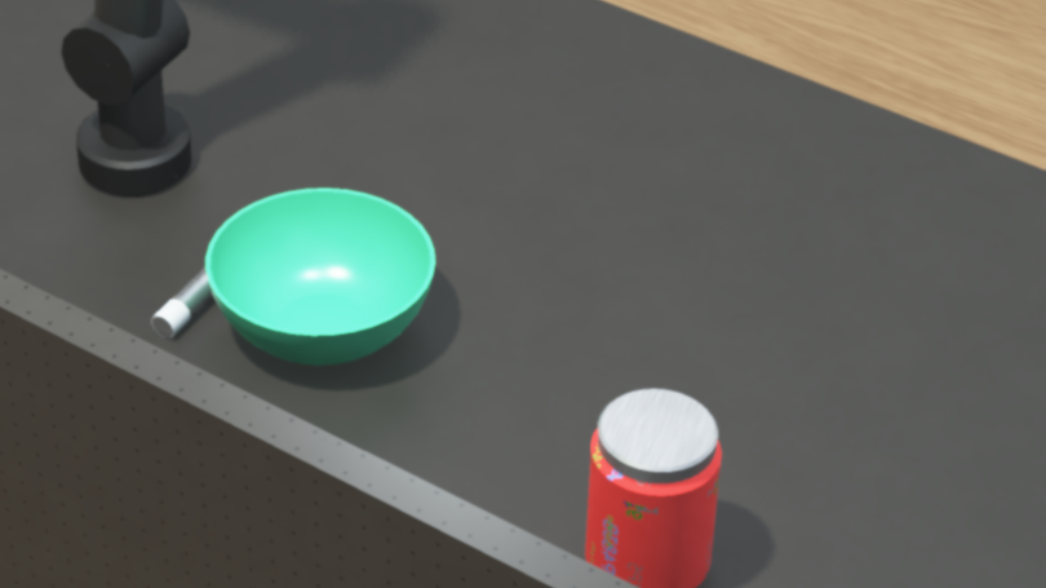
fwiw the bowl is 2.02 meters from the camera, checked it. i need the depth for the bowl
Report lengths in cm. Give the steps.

Distance ≈ 202.0 cm (given)
Answer: 202.0 cm
